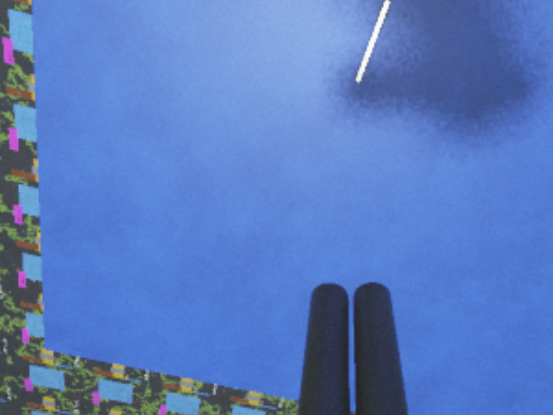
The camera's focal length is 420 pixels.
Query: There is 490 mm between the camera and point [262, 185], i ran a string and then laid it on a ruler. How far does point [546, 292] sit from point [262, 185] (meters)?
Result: 0.379
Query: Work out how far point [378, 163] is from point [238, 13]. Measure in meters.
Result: 0.212
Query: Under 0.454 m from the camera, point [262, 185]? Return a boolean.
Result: False
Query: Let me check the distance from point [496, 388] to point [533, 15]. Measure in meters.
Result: 0.504
